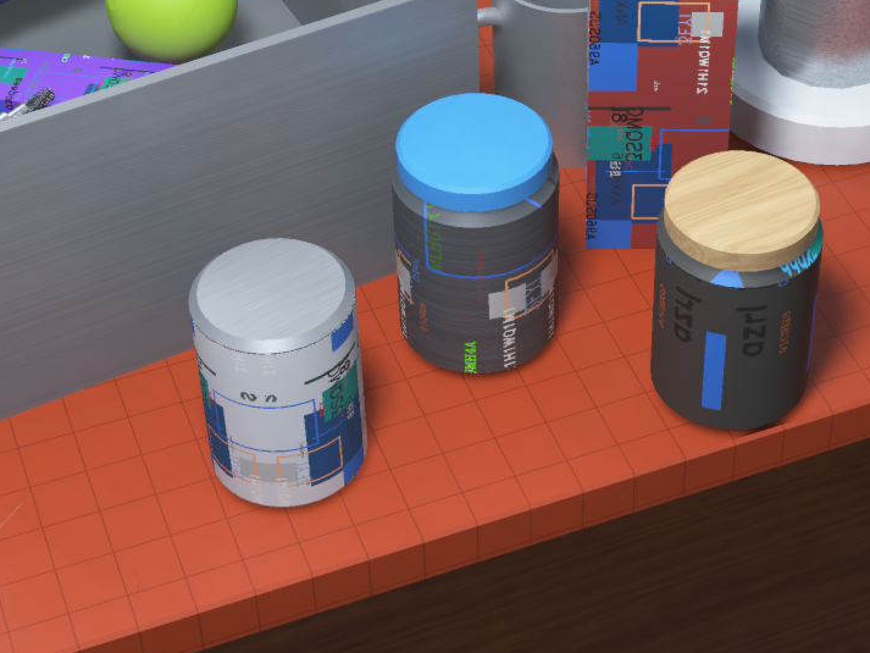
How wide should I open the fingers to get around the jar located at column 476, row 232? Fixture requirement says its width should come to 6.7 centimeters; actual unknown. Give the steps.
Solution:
Depth ≈ 105.1 cm
Edge pixels: (394, 233), (558, 233)
Apparent size = 558 - 394 = 164 px
Focal length ≈ 2200 px
Actual size = depth × apparent size / focal length = 105.1 × 164 / 2200 = 7.8 cm
